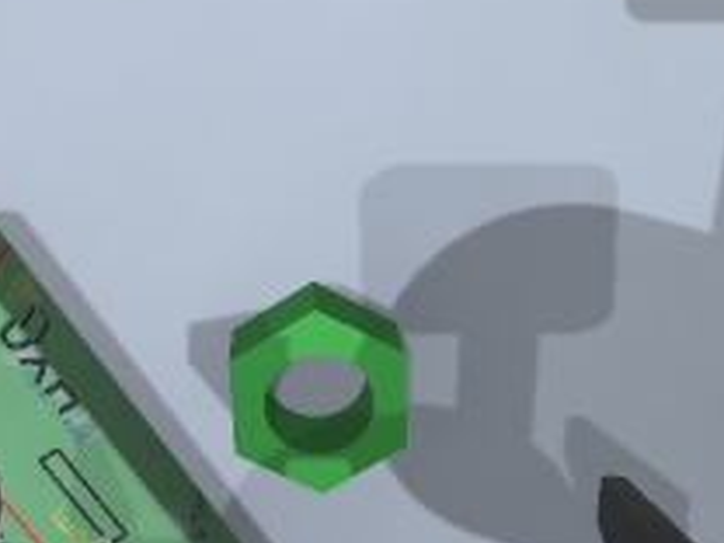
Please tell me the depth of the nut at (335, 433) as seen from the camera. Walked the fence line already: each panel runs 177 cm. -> Estimated at 25.1 cm.
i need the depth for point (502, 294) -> Point (502, 294) sits about 25.6 cm away.
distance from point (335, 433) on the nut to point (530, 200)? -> They're about 6.9 cm apart.
